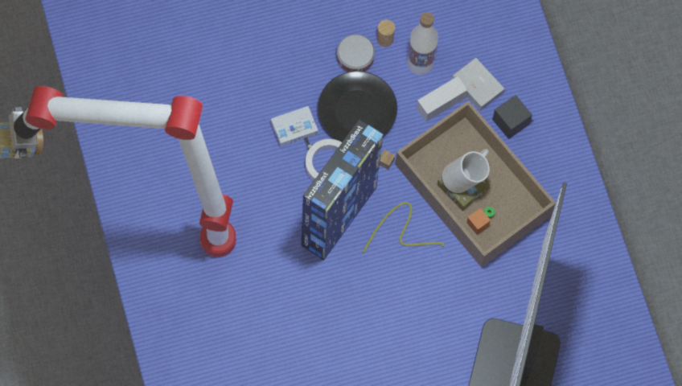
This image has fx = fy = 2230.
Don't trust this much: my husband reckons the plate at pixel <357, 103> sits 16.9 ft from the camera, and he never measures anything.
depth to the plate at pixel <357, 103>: 16.2 ft
